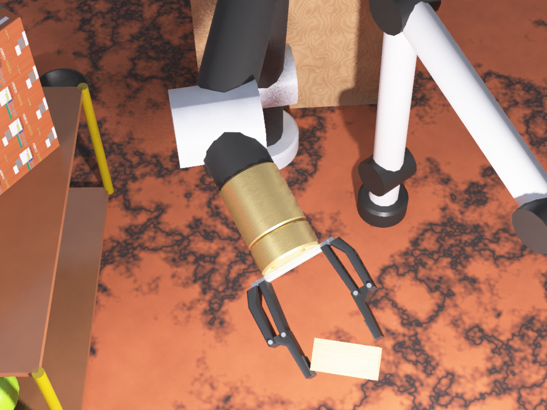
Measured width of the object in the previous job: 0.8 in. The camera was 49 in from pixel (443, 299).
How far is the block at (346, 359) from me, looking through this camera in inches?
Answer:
35.3
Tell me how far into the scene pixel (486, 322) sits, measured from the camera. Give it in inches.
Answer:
48.2
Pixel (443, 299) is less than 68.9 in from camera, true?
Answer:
Yep.
